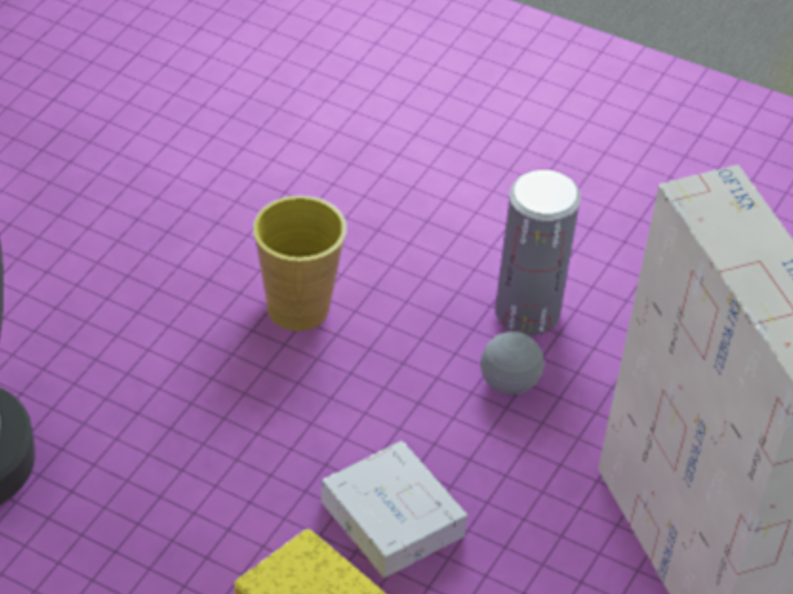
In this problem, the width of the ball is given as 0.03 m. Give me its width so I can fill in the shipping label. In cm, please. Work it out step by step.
True span = 3.0 cm (from the question)
Answer: 3.0 cm
